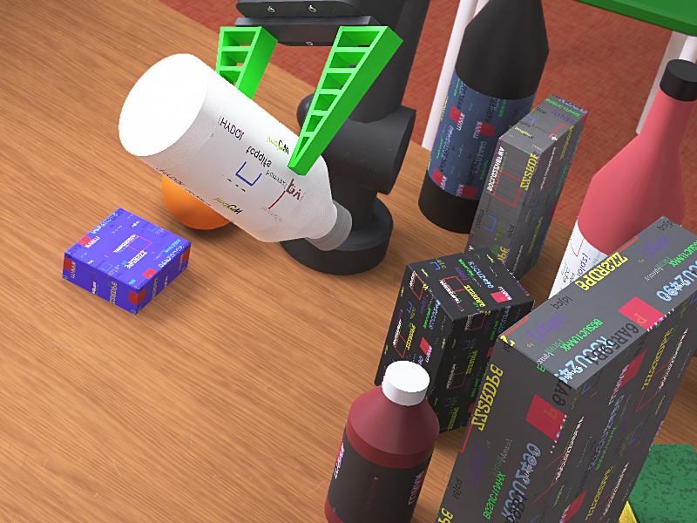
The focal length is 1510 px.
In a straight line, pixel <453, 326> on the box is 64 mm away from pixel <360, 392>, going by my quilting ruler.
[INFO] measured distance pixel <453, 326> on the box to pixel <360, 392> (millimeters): 64
